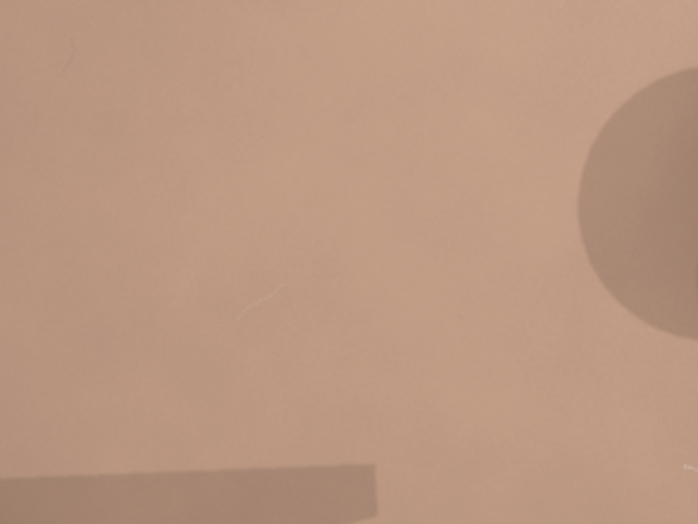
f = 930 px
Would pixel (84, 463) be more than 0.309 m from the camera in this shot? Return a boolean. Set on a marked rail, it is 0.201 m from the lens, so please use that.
False.

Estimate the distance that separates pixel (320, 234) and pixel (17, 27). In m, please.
0.07

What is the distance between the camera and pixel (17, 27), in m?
0.187

